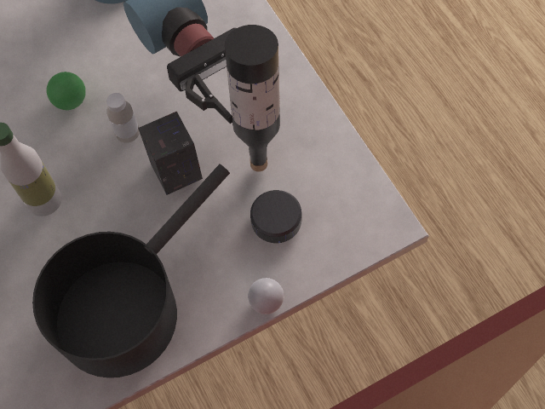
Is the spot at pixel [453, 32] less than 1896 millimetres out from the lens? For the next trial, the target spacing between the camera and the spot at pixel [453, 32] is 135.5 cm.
nope
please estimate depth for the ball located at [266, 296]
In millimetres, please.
1273 millimetres
